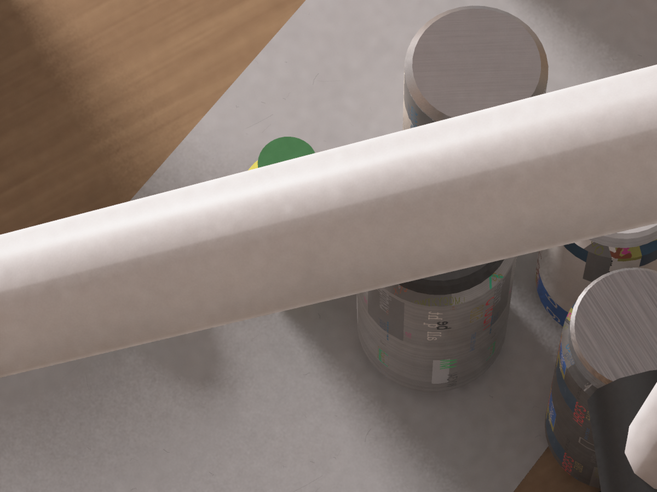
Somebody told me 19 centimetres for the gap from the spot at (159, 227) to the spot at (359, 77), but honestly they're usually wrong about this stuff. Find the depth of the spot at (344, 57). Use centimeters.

134.2

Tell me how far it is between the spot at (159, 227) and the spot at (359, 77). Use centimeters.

56.2

